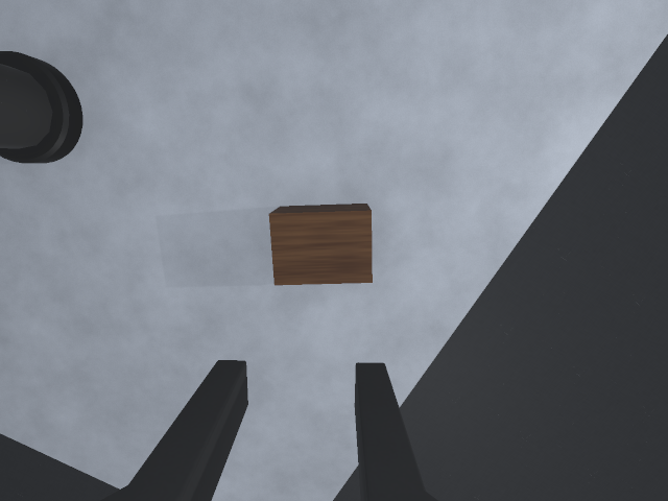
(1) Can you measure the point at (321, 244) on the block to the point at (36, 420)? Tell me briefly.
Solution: They're about 38.5 cm apart.
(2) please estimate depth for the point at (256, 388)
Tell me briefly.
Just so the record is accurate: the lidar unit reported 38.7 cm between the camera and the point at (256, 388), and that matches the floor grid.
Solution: 38.7 cm from the camera.
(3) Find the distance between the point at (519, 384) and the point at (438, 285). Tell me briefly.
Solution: I get 124.5 cm.
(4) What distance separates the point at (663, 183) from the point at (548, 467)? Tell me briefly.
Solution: Straight line: 111.5 cm.
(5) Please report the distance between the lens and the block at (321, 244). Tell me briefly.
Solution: Depth: 29.5 cm.
